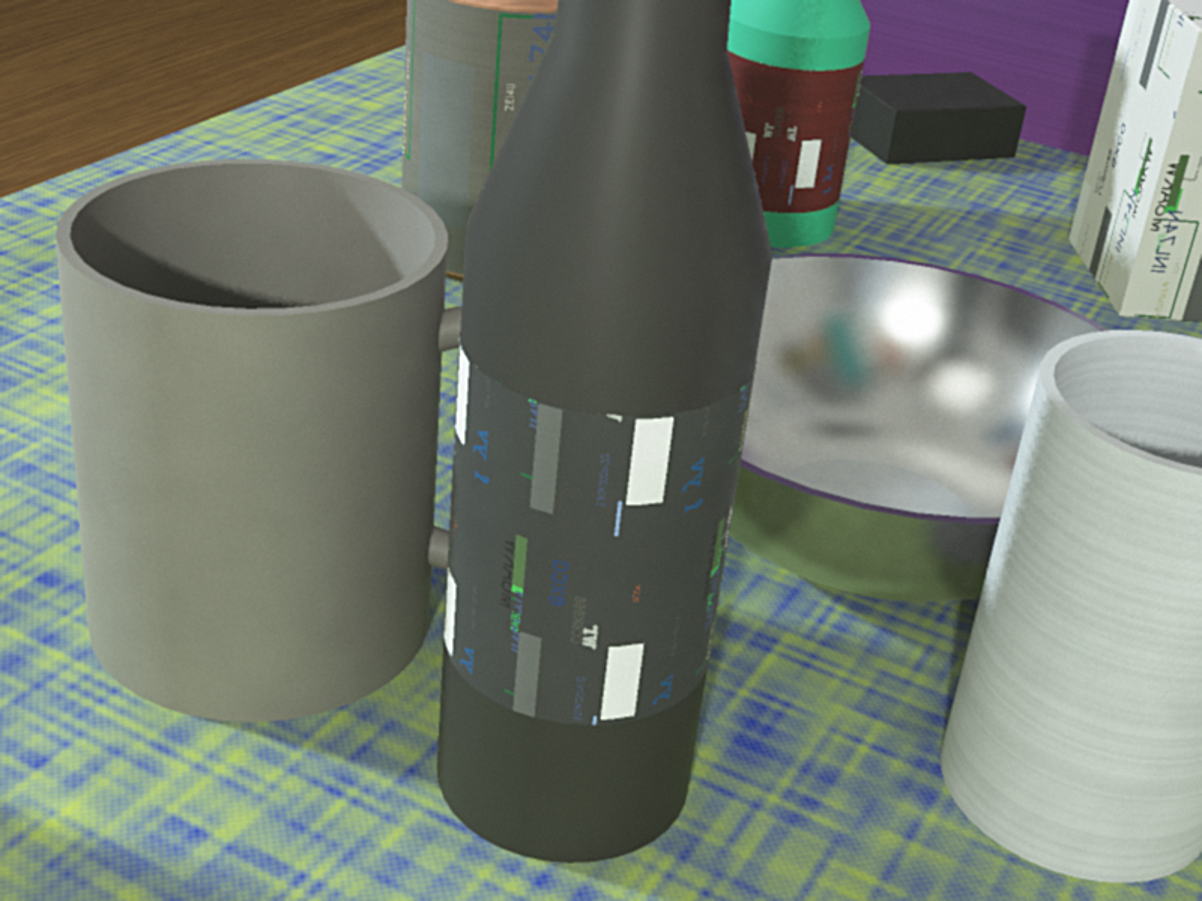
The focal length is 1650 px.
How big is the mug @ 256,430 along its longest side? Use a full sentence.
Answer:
Along its longest axis, the mug @ 256,430 measures 13.9 cm.
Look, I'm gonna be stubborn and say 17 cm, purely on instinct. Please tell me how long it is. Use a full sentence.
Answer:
The overall length of the mug @ 256,430 works out to 13.9 cm.
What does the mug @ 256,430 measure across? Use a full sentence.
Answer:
The mug @ 256,430 measures 8.4 cm across.
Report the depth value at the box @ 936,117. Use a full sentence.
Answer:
In camera coordinates, the box @ 936,117 has a depth of 76.5 cm.
